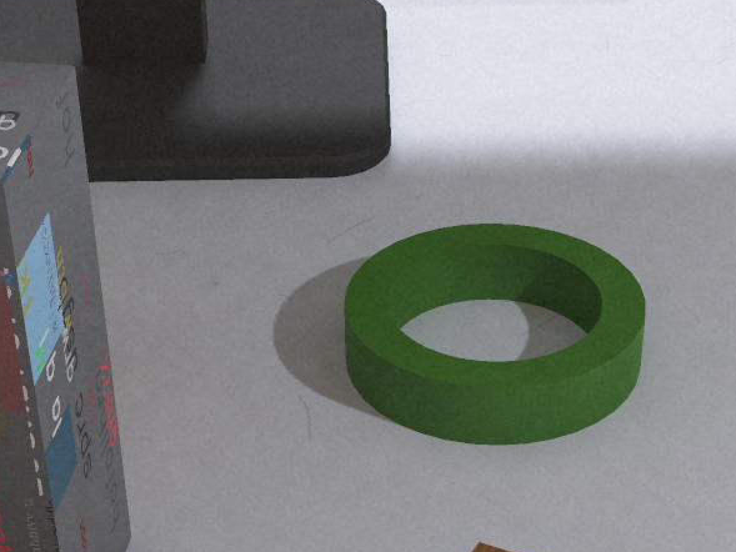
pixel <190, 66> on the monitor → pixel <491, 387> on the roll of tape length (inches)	11.7
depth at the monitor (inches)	33.2
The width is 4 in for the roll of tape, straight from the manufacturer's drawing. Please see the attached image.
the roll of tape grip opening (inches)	4
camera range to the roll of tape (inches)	24.3
